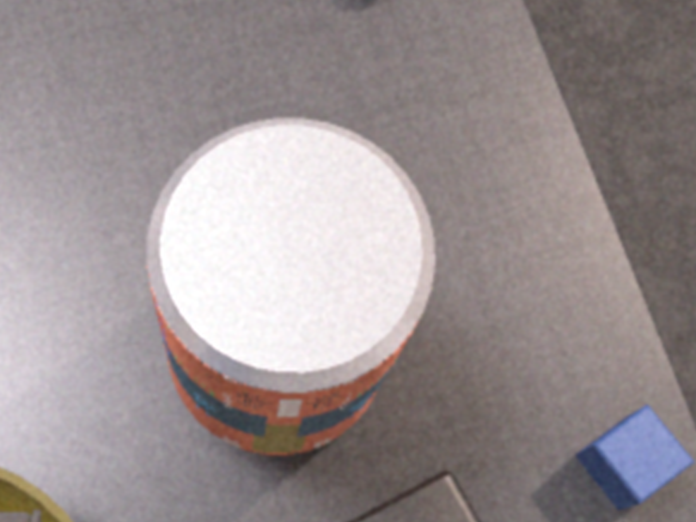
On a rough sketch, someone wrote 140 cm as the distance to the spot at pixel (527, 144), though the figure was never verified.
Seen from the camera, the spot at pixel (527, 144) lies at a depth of 42.6 cm.
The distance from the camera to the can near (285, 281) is 28.6 cm.
